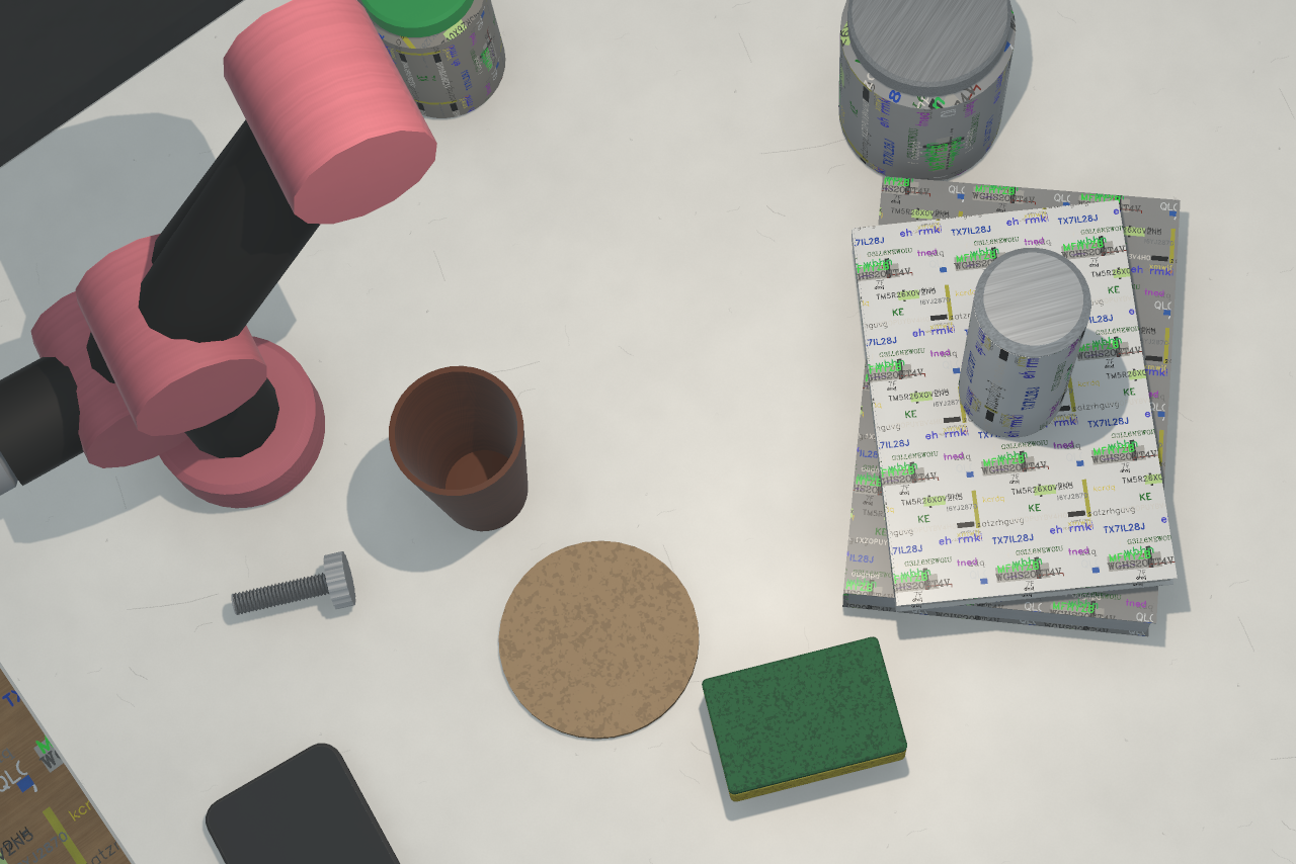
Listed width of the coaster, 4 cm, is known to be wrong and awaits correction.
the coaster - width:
10.3 cm
